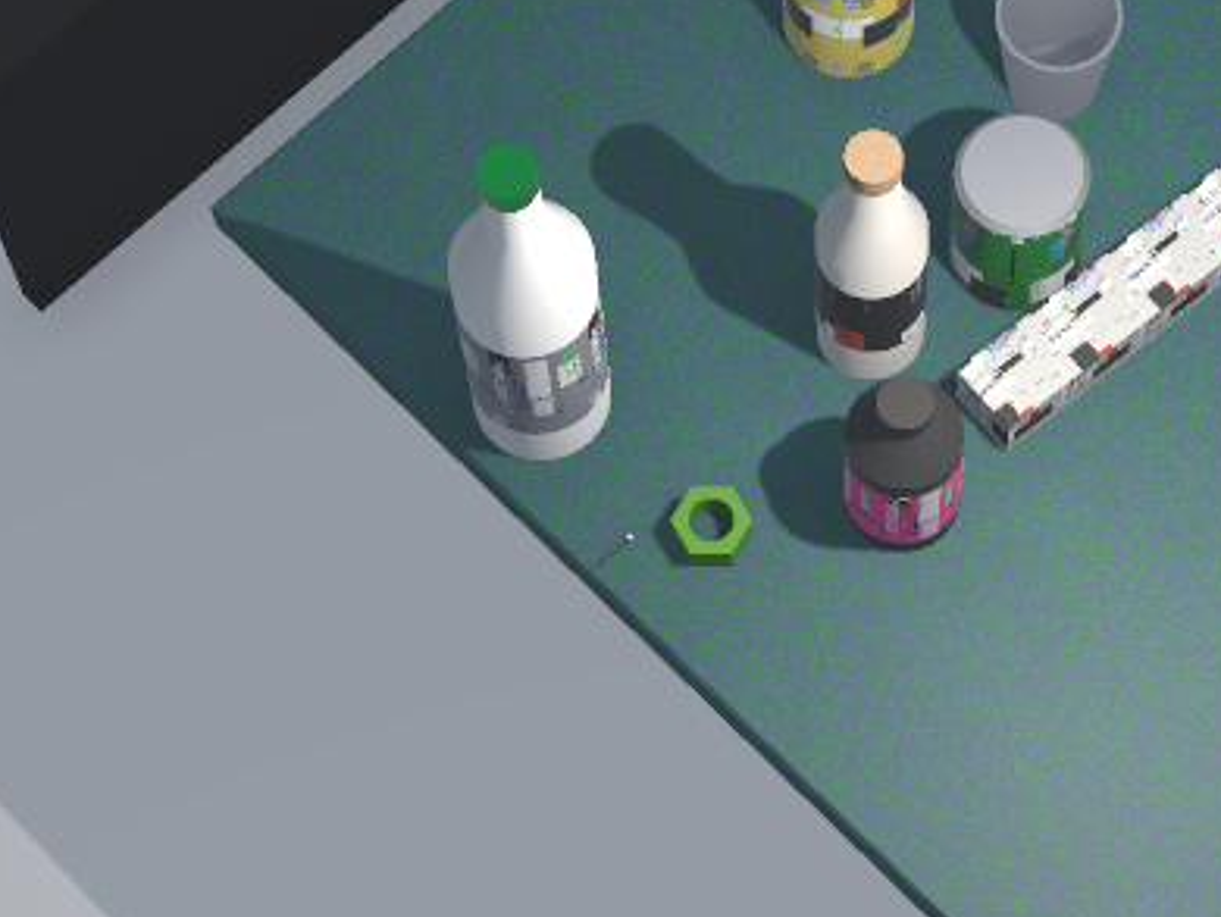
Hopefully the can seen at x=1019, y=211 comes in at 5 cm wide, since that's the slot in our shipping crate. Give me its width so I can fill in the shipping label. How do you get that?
Depth ~ 248.9 cm
Endpoints: (951, 207), (1086, 215)
Size in the image = sqrt((1086 - 951)**2 + (215 - 207)**2) = 135 px
Focal length ~ 4640 px
Actual size = depth * size in the image / focal length = 248.9 * 135 / 4640 = 7.2 cm
